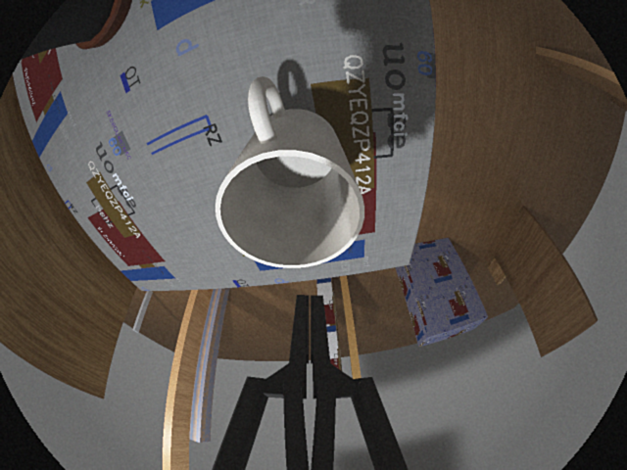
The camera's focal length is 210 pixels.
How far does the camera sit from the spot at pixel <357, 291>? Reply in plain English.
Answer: Estimated at 190.9 centimeters.
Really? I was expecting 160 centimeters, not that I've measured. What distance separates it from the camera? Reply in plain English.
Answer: 190.9 centimeters.
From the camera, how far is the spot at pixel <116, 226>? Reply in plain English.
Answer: The depth is 25.5 centimeters.
